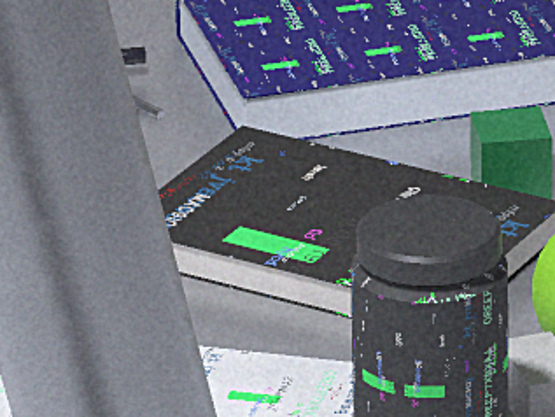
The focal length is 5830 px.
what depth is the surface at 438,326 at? About 2.54 metres
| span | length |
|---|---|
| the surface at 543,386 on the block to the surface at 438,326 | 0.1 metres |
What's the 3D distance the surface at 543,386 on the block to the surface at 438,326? 0.1 metres
